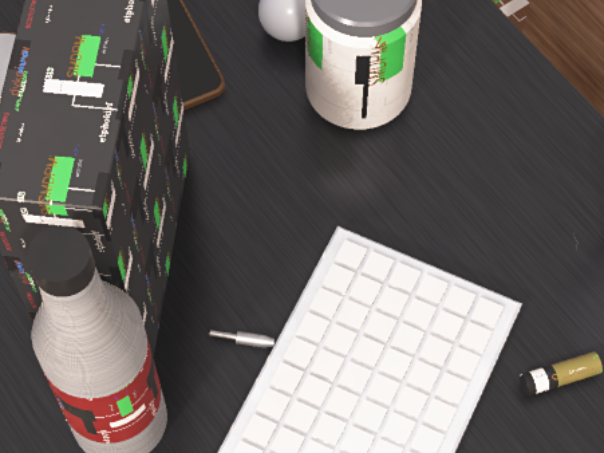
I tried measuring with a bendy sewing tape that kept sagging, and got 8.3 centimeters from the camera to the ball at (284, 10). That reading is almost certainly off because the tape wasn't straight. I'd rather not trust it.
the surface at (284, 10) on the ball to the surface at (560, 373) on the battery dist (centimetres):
31.2
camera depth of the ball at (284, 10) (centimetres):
95.2
